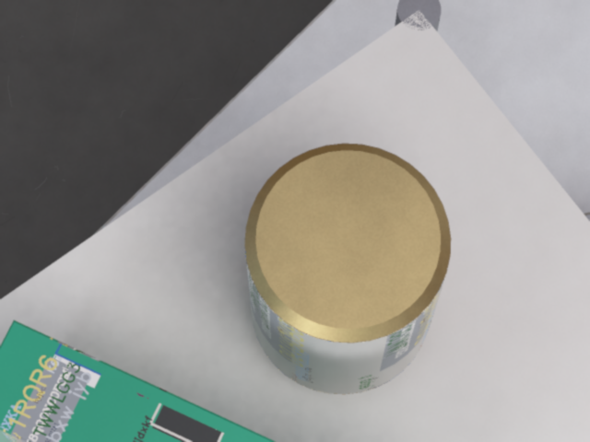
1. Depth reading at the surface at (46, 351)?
686 mm
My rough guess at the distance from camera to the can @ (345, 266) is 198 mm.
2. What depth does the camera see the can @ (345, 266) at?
673 mm
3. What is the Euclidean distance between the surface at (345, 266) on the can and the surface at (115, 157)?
1336 mm
